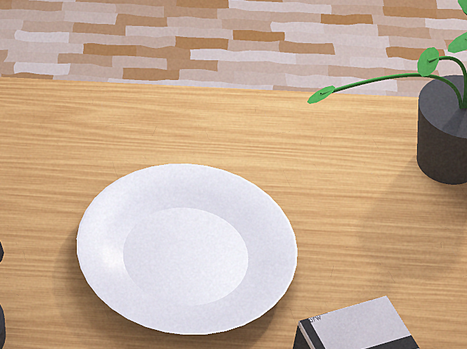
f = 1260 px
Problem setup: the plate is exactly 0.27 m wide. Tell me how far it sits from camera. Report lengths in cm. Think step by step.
Real span = 27.0 cm, as given
Opposite edges: (77, 249), (297, 249)
Apparent span = 297 - 77 = 220 px
Depth = focal length * real span / apparent span = 1260 * 27.0 / 220 = 154.6 cm
